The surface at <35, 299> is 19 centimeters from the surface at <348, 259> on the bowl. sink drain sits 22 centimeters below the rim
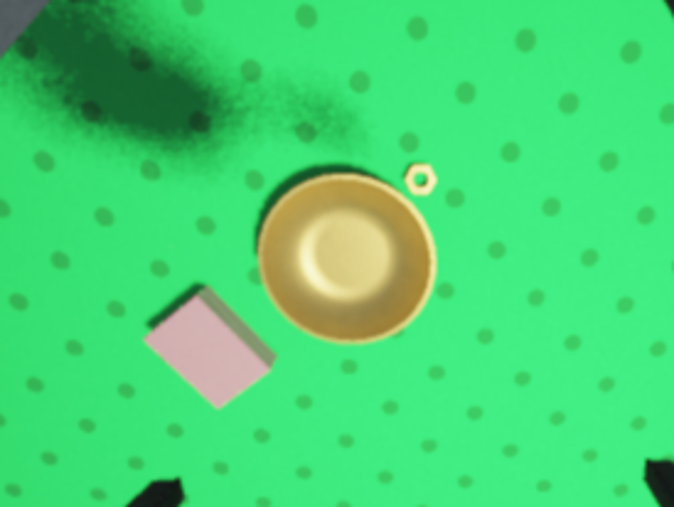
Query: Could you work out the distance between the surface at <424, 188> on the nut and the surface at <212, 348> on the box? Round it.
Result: 16 centimeters
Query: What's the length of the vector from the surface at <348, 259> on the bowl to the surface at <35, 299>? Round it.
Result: 19 centimeters
